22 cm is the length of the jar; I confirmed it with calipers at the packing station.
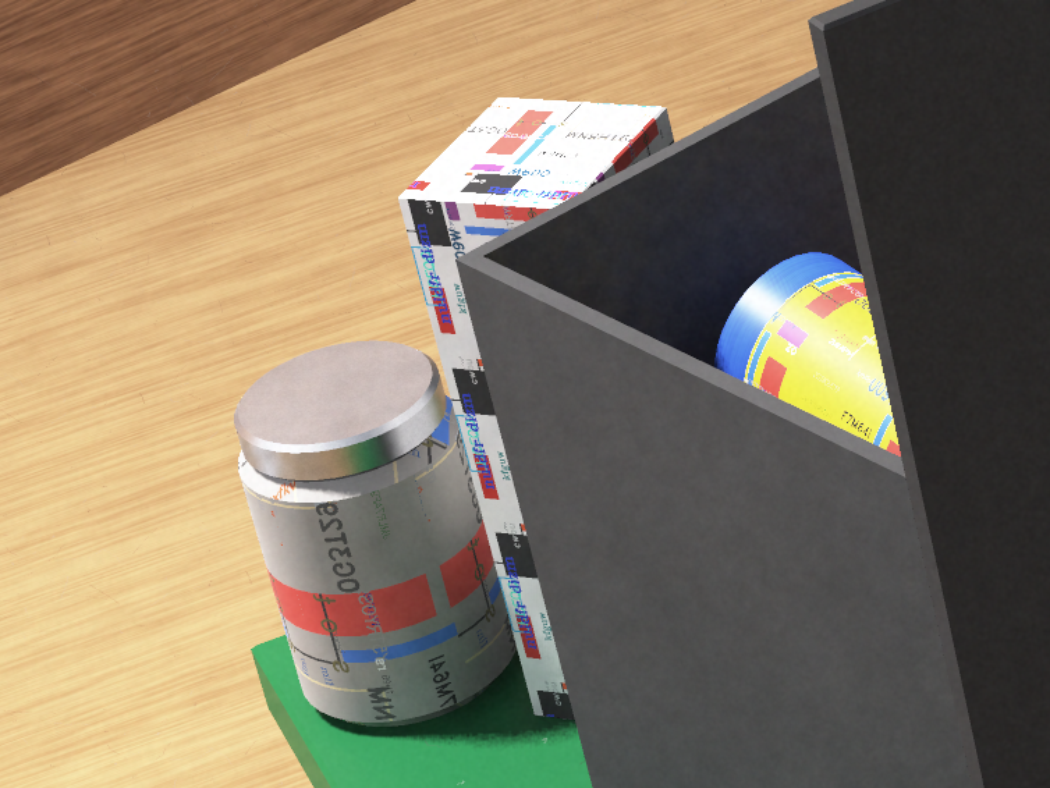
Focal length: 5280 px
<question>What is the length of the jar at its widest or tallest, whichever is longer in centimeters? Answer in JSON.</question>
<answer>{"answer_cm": 22}</answer>
